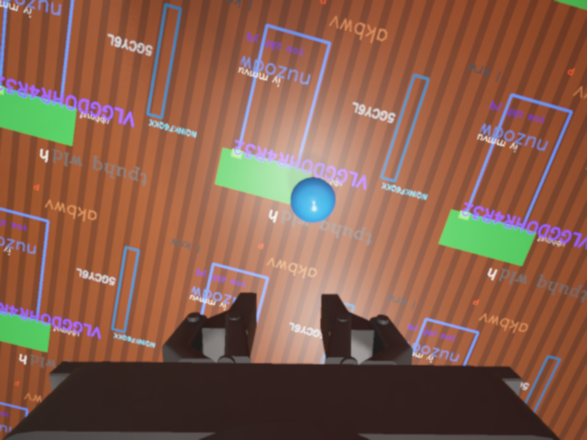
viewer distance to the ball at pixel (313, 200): 25.5 cm
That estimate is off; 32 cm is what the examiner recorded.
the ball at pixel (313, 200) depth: 32 cm
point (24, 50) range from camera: 34.8 cm
